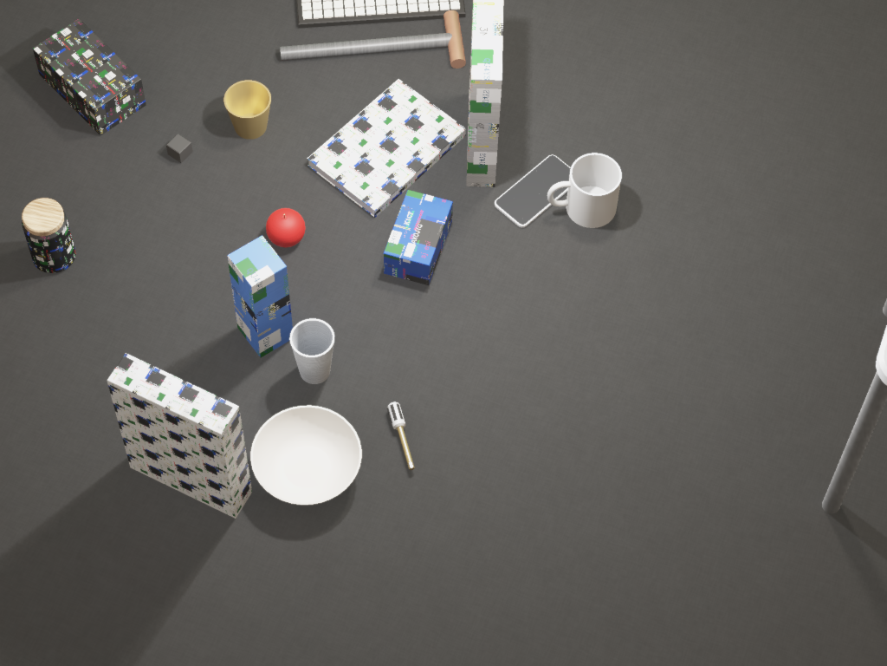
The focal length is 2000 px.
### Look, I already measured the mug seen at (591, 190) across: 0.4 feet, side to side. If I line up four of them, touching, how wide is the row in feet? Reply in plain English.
That would be 1.6 feet.

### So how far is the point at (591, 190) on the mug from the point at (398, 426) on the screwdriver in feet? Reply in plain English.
Straight line: 1.9 feet.

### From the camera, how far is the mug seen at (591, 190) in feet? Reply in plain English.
The camera is 11.5 feet from the mug seen at (591, 190).

